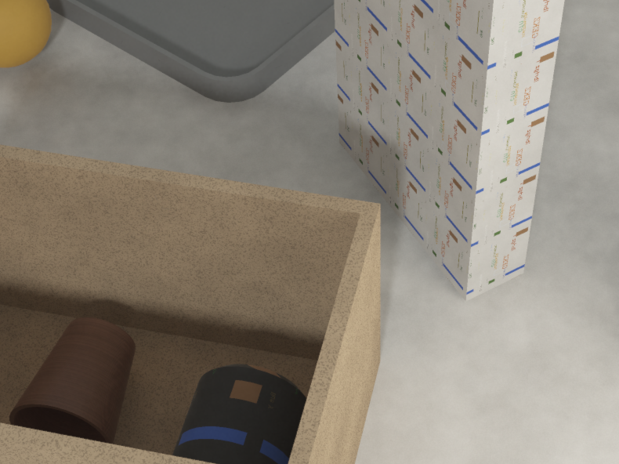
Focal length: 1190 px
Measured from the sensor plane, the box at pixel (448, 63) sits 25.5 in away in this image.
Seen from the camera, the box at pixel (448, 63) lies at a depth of 25.5 in.
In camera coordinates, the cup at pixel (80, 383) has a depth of 26.3 in.
